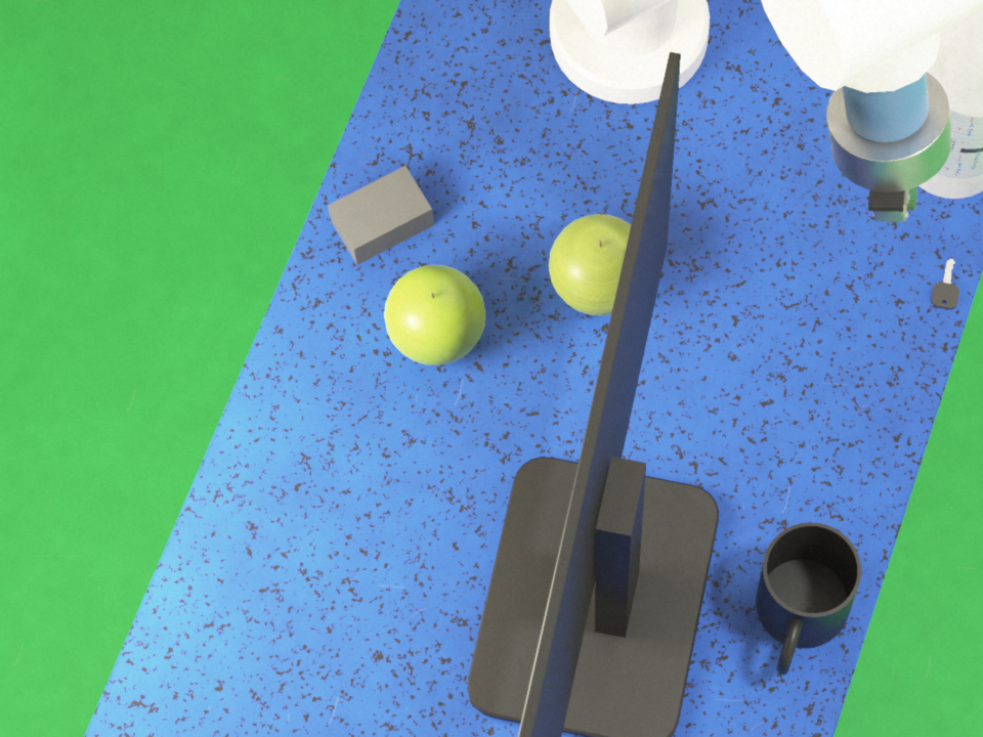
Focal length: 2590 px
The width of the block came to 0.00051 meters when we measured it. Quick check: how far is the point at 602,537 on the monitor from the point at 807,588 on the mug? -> approximately 0.31 meters
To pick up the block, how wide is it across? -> About 0.08 meters, going by the photo. Is 0.00051 meters a typo?
